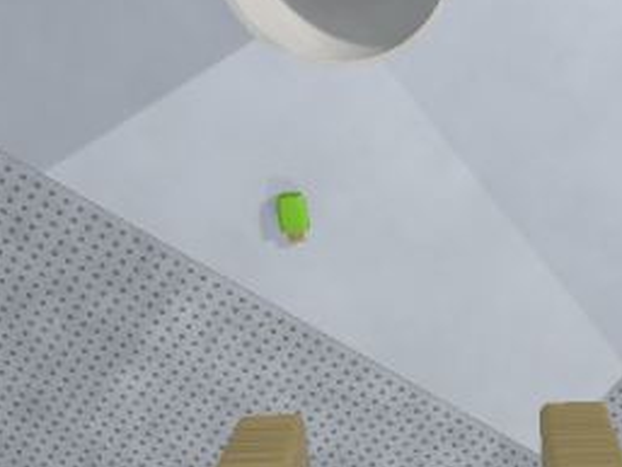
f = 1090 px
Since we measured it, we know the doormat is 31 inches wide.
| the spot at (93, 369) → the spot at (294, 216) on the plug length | 46.7 inches |
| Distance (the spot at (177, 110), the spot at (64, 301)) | 44.7 inches |
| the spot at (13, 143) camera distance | 21.8 inches |
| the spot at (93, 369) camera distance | 65.8 inches |
